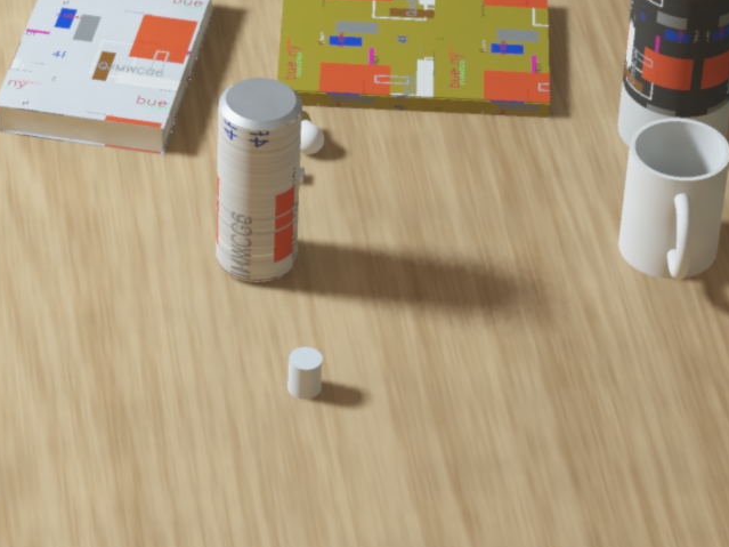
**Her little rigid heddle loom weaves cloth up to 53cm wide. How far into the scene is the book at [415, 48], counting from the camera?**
About 251cm

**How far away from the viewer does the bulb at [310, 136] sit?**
About 242cm

